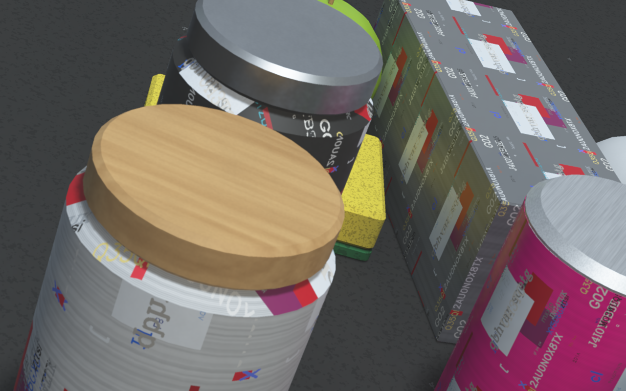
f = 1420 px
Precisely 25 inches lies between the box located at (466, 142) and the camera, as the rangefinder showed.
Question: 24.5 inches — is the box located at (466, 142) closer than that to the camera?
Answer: No

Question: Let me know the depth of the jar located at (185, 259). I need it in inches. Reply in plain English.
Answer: The scene depth at the jar located at (185, 259) is 15.7 inches.

